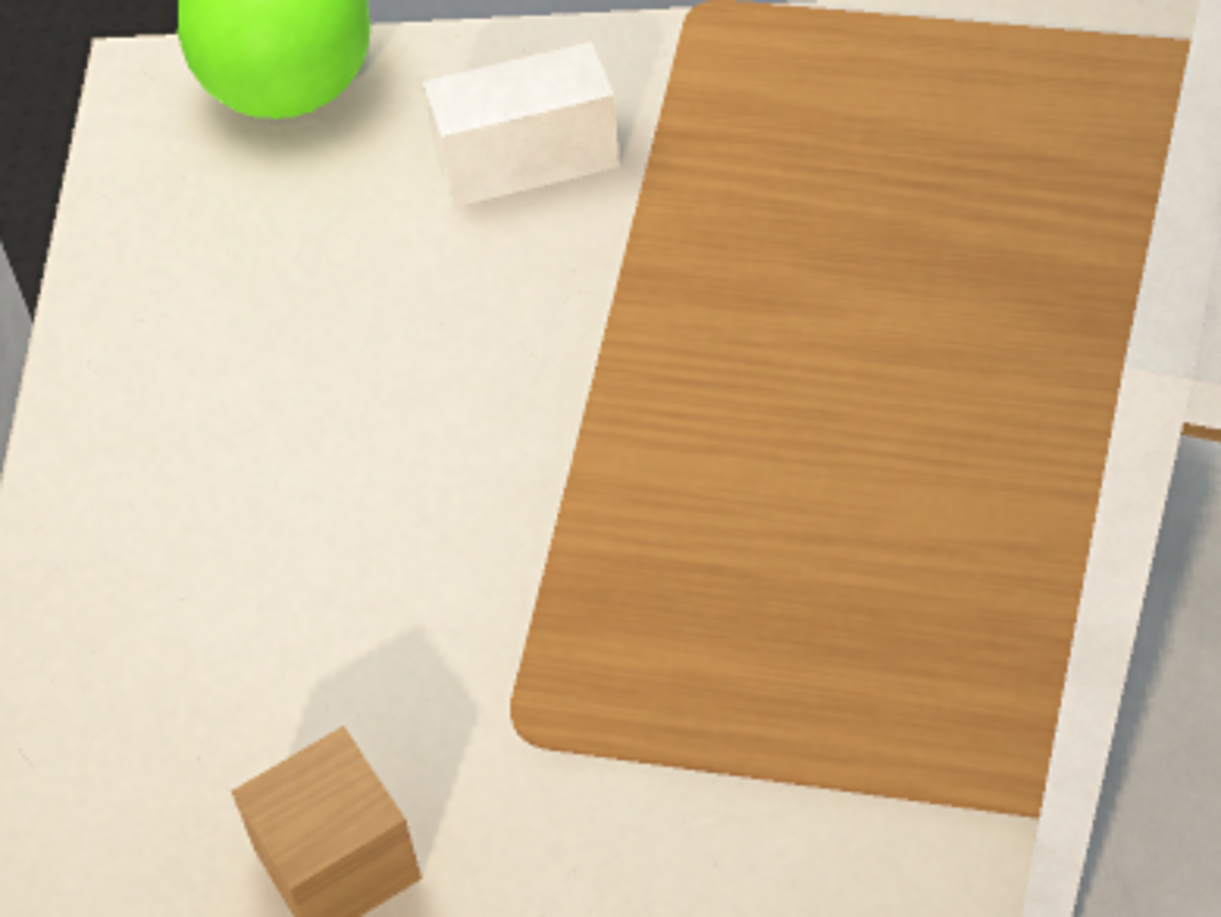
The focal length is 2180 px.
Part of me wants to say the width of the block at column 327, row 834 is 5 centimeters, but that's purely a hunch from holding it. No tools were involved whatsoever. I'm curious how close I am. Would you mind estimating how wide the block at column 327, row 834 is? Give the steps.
Distance ≈ 69.5 cm
Endpoints: (267, 871), (390, 797)
Size in pixels = √((390 - 267)² + (871 - 797)²) = 144 px
Physical size = distance × size in pixels / focal length = 69.5 × 144 / 2180 = 4.6 cm
